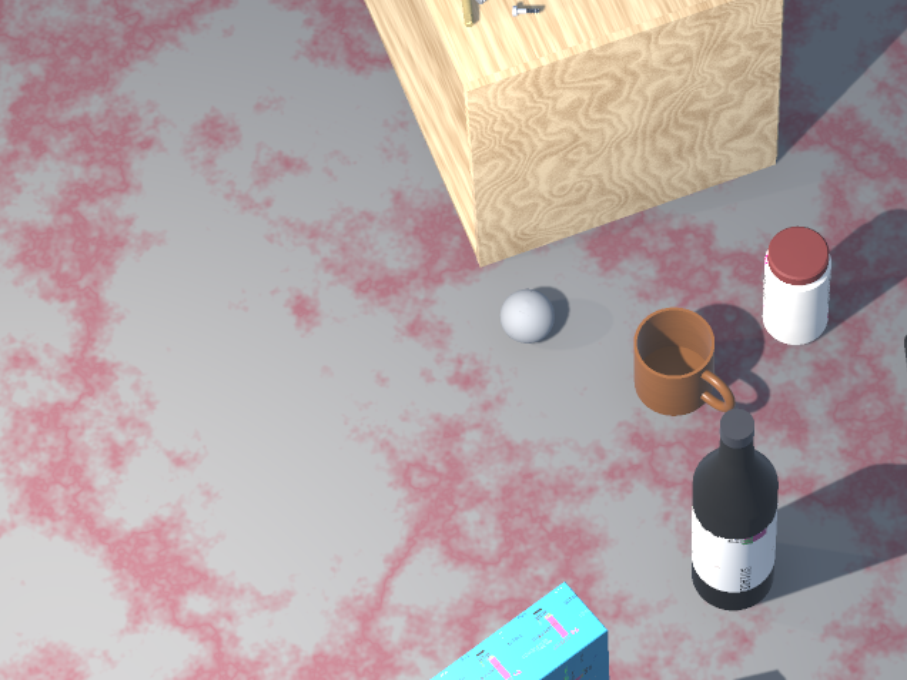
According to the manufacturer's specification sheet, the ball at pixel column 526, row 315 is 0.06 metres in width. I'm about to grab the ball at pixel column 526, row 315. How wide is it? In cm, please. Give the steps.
Real size ≈ 6.0 cm (your figure)
Answer: 6.0 cm
